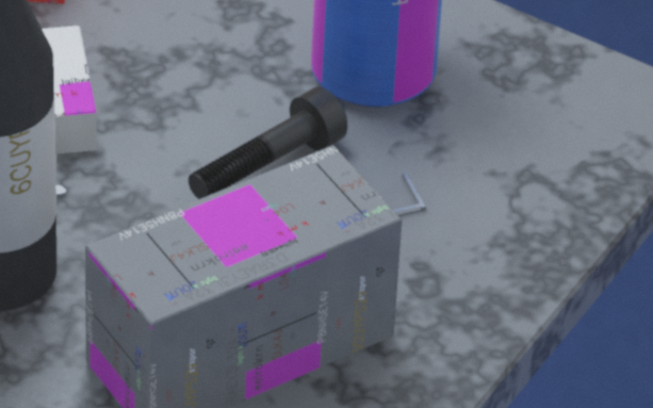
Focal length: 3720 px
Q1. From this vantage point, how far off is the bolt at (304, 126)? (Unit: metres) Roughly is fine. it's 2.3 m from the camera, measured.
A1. 2.3 m.

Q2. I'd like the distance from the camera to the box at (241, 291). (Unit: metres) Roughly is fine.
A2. 2.1 m.

